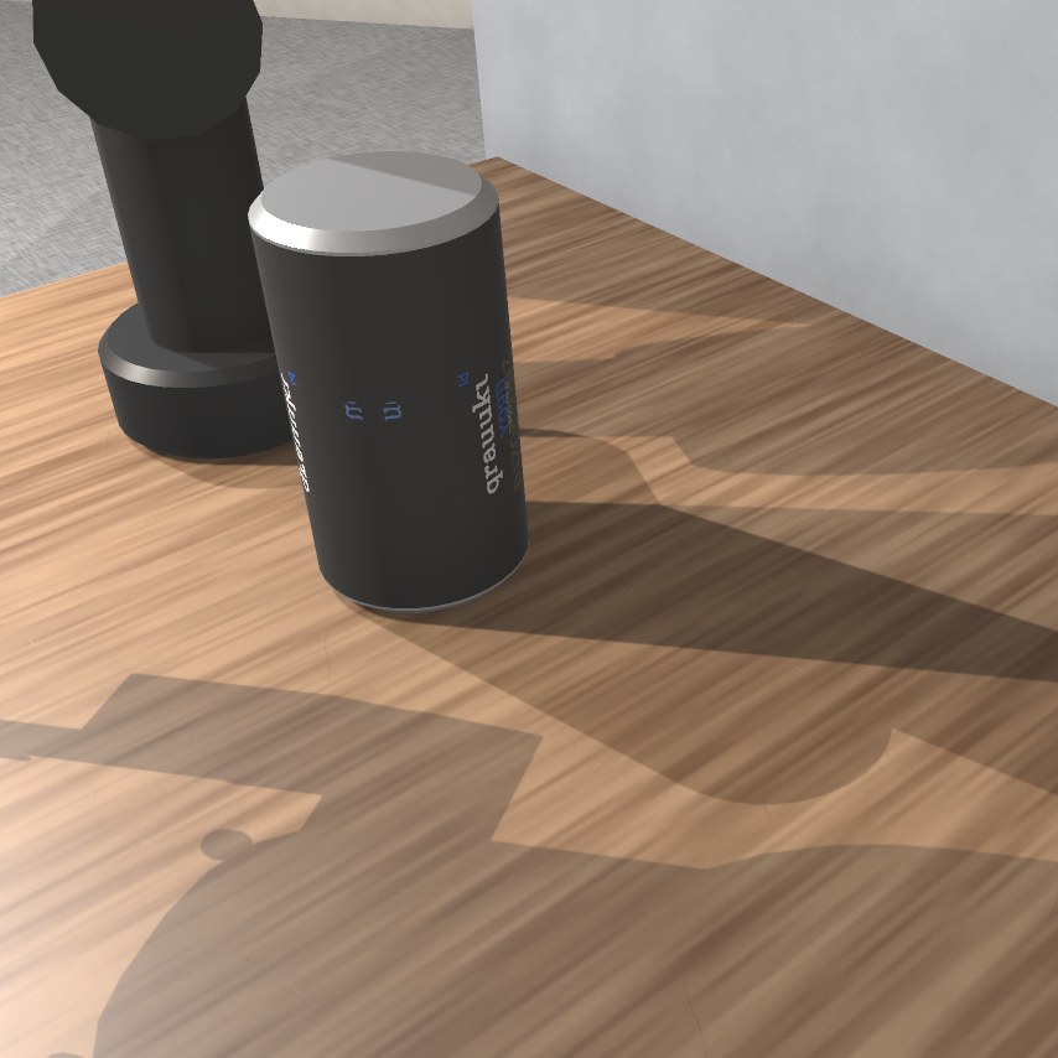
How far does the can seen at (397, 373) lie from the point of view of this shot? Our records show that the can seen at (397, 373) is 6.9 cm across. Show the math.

True span = 6.9 cm (as stated)
Edge pixels: (286, 403), (512, 358)
Span in pixels = sqrt((512 - 286)**2 + (403 - 358)**2) = 230 px
Focal length ~ 1340 px
Distance = focal length * true span / span in pixels = 1340 * 6.9 / 230 = 40.2 cm
